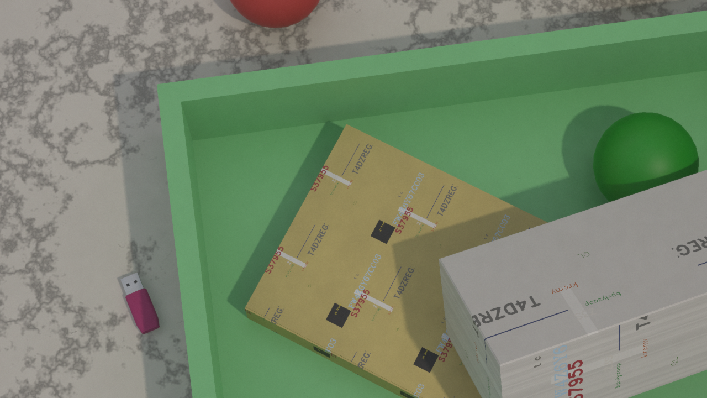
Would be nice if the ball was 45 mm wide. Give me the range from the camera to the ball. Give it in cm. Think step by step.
Physical size ≈ 6.3 cm
Edge pixels: (593, 167), (689, 135)
Apparent size = √((689 - 593)² + (167 - 135)²) = 101 px
Focal length ≈ 1450 px
Distance from the camera = focal length · physical size / apparent size = 1450 · 6.3 / 101 = 90.4 cm
